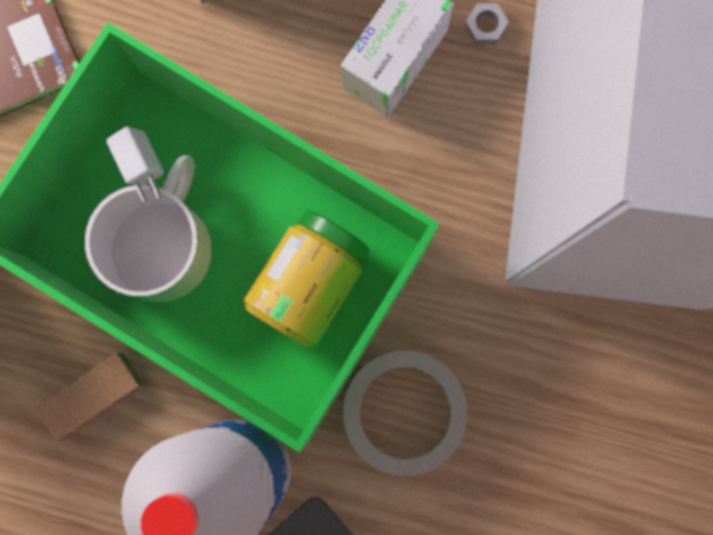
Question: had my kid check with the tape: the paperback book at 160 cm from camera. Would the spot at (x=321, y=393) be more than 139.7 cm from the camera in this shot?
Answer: no

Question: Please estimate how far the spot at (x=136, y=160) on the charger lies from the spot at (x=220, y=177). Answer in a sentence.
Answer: A straight line from the spot at (x=136, y=160) on the charger to the spot at (x=220, y=177) would be 11.7 cm long.

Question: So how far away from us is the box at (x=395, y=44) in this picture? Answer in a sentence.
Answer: The distance between the lens and the box at (x=395, y=44) is 85.7 cm.

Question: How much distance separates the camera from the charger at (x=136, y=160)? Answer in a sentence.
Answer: Measured from the camera, the charger at (x=136, y=160) is 81.3 cm away.

